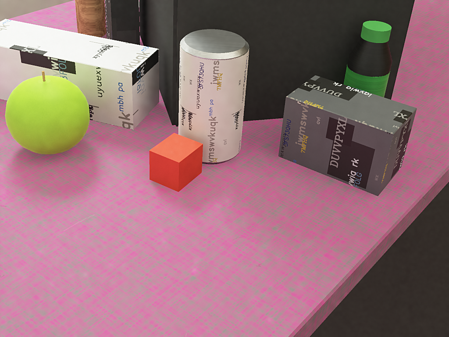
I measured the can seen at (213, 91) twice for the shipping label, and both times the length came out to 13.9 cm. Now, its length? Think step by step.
Actual size = 13.9 cm, as given
No estimate is needed, so the answer is 13.9 cm.
